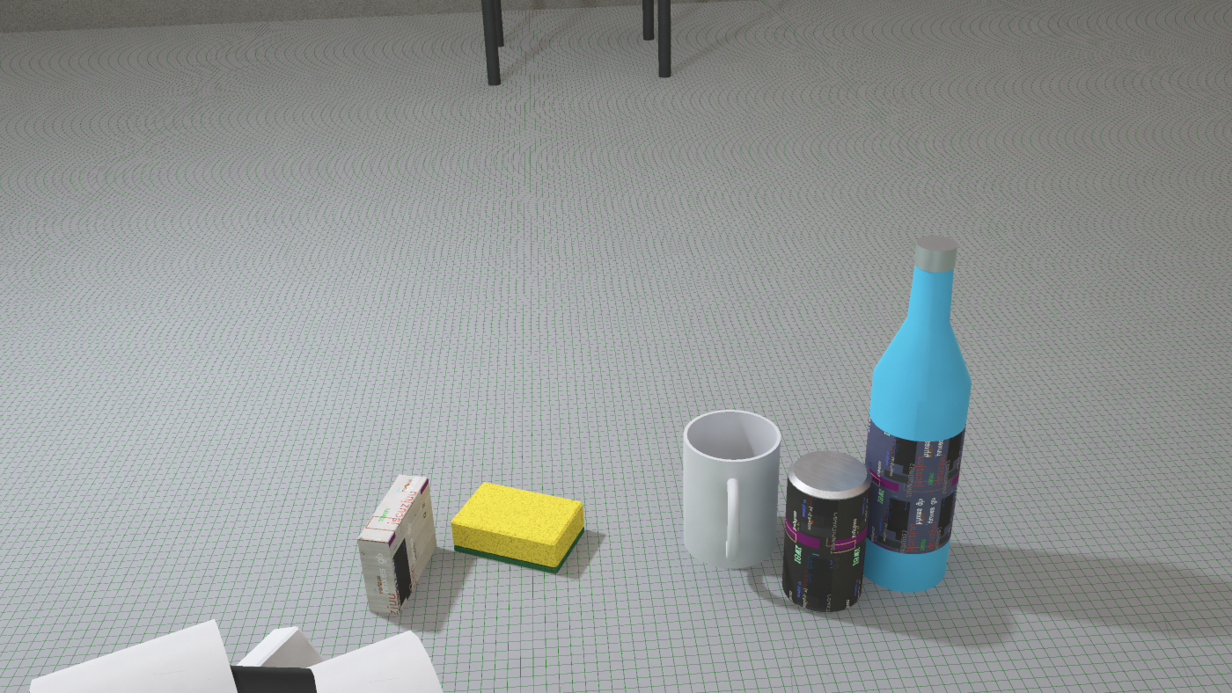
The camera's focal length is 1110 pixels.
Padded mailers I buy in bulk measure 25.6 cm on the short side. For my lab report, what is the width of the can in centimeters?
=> 6.3 centimetres
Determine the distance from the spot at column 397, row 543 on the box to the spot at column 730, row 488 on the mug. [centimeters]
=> 27.8 centimetres
